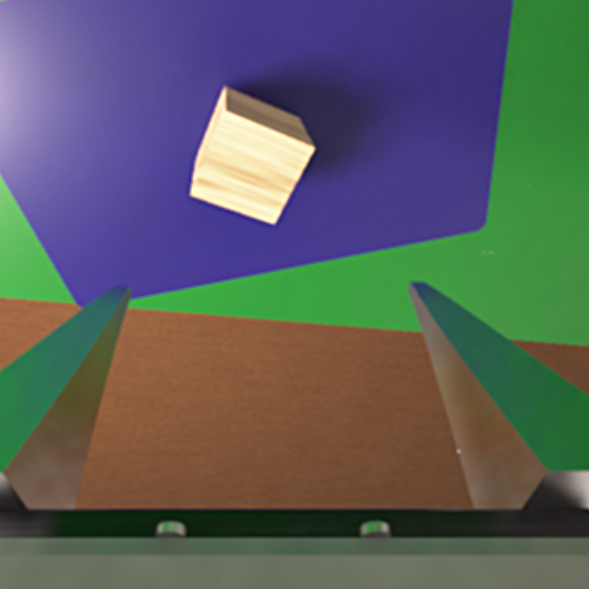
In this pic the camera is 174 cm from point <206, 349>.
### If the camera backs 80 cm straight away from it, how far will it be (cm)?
254 cm

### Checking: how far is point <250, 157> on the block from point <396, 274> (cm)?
roughly 24.2 cm

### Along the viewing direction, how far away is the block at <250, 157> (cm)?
roughly 26.2 cm

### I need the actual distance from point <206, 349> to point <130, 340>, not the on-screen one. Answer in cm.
roughly 31.3 cm

